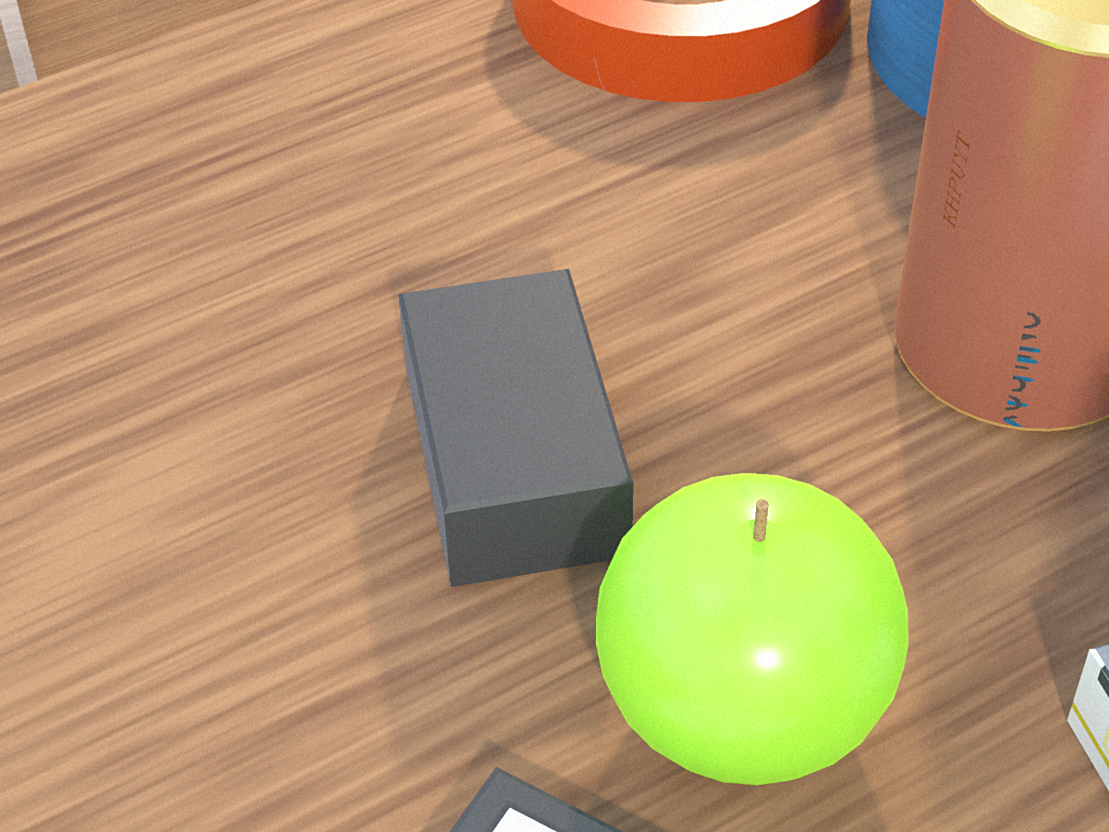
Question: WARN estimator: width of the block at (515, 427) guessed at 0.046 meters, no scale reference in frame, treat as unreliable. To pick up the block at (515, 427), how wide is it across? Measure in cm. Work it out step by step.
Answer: Distance ≈ 45.2 cm
Endpoints: (421, 444), (609, 405)
Apparent size = √((609 − 421)² + (444 − 405)²) = 192 px
Focal length ≈ 1930 px
True size = distance × apparent size ÷ focal length = 45.2 × 192 ÷ 1930 = 4.5 cm
